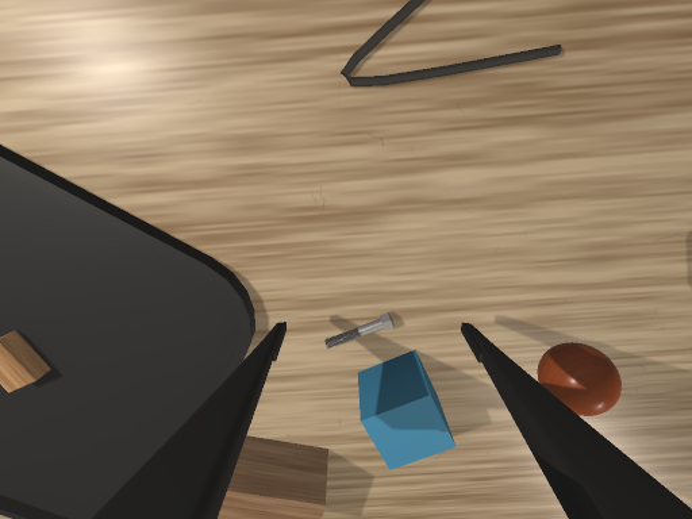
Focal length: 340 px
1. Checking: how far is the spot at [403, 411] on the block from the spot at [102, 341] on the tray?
Somewhere around 0.182 m.
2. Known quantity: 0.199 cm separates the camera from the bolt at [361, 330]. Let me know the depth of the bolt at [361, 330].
0.199 cm can't be right. It looks like about 0.199 m.
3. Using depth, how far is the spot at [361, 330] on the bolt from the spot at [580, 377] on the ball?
The distance is about 0.118 m.
